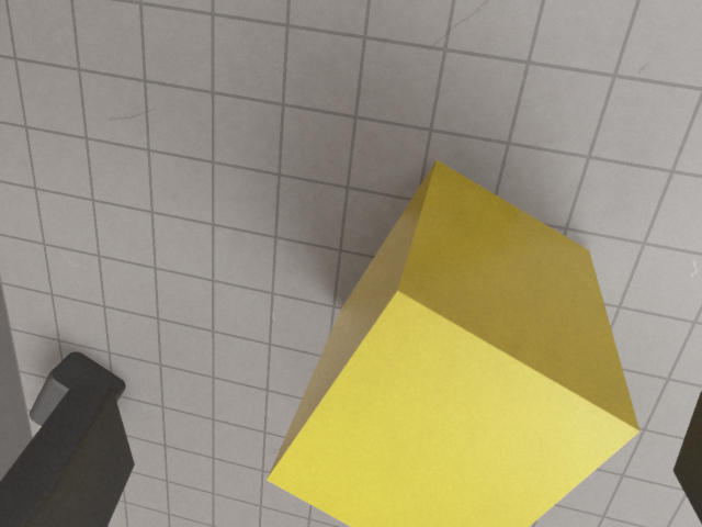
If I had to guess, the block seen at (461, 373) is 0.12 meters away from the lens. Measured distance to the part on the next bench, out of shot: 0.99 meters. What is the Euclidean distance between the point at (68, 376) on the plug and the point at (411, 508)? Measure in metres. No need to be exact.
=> 0.15
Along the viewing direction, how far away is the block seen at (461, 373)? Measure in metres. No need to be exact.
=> 0.11
